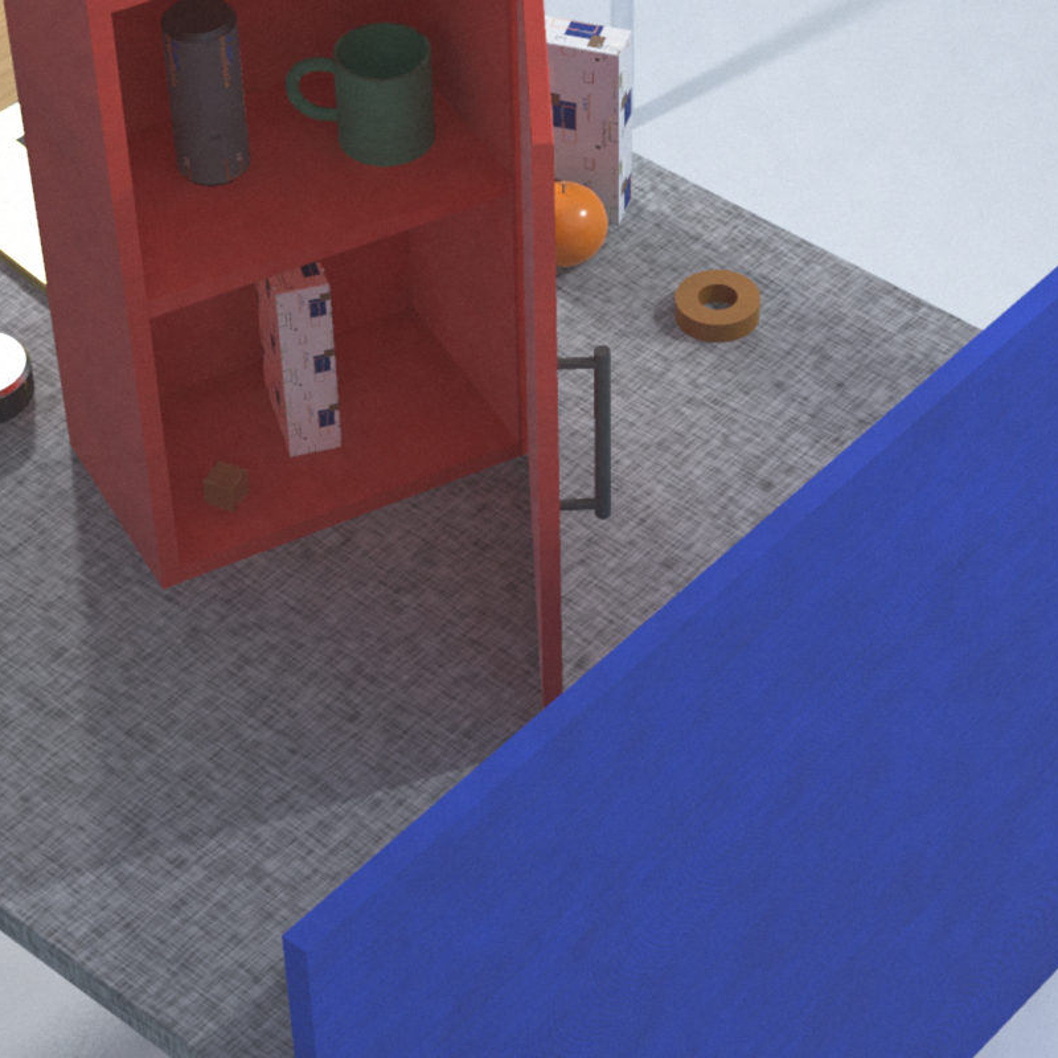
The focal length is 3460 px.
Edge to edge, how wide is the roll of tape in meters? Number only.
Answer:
0.07
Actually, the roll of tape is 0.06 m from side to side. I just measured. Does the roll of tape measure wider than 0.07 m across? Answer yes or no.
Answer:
no
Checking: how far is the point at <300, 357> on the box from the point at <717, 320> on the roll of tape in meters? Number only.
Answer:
0.32
